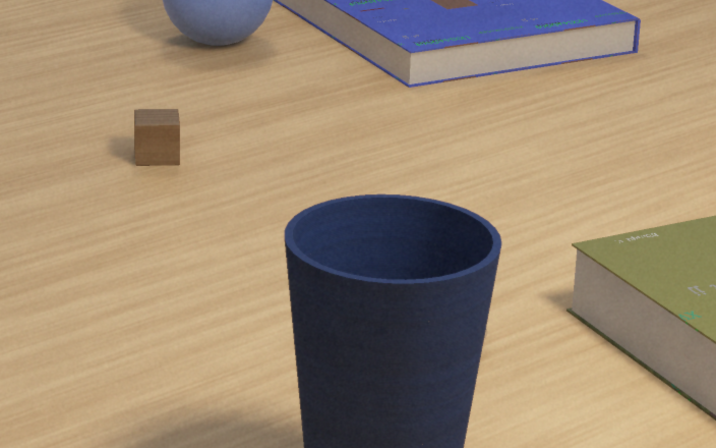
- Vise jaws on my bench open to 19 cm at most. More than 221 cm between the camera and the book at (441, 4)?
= no
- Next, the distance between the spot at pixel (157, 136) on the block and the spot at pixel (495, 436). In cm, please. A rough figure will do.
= 31
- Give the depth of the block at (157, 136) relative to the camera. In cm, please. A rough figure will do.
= 103
